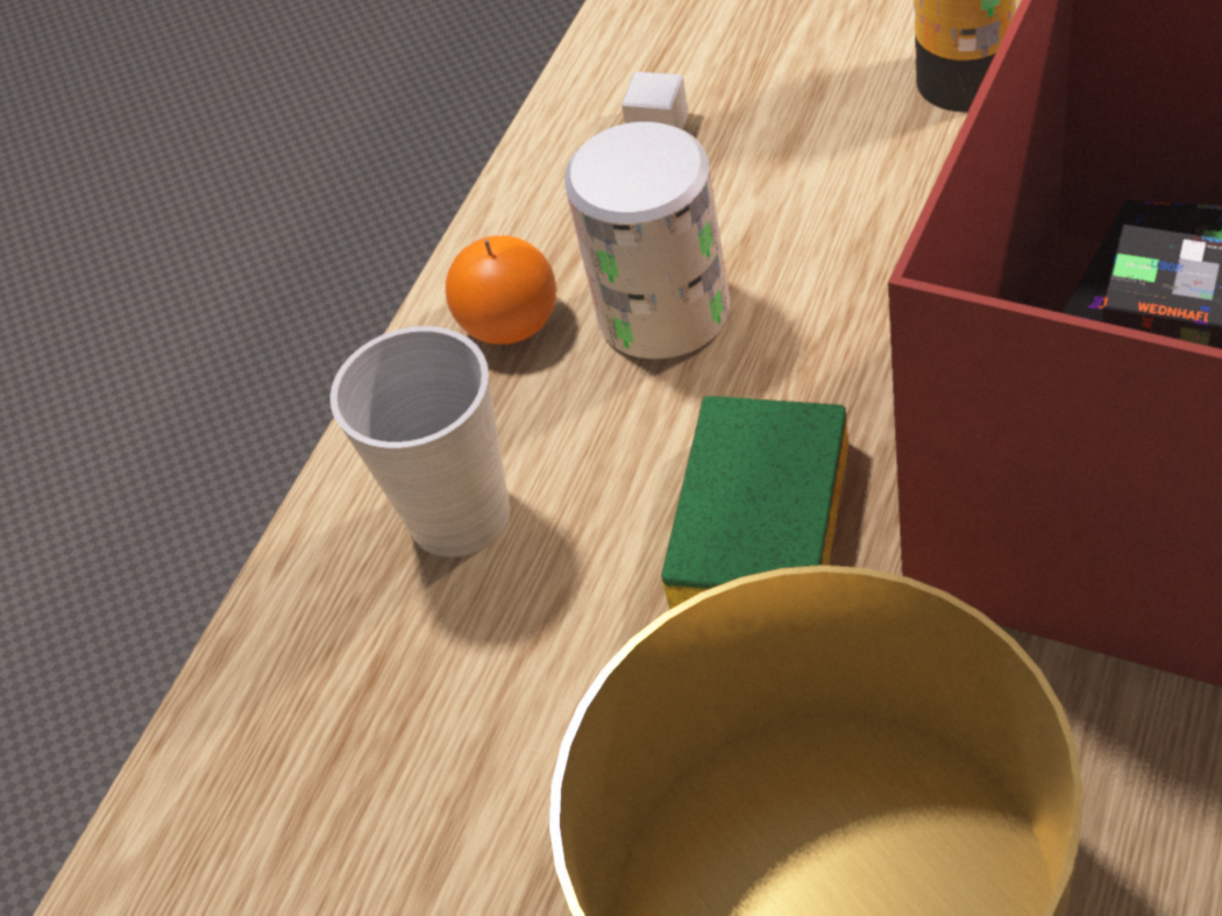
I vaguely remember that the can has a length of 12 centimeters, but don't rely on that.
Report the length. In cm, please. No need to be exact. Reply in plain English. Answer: About 13 centimeters, I think.
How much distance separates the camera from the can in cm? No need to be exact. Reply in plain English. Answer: About 87 centimeters from the camera.
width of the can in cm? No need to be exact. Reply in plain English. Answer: roughly 7 centimeters
